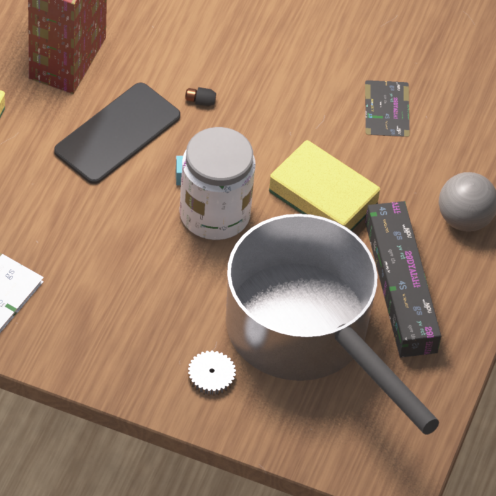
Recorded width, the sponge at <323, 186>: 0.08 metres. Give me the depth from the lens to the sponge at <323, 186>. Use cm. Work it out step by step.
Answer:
True size = 8.0 cm (given)
Edge pixels: (307, 214), (341, 162)
Apparent size = √((341 - 307)² + (214 - 162)²) = 62 px
Focal length ≈ 2640 px
Depth = focal length × true size / apparent size = 2640 × 8.0 / 62 = 340.6 cm
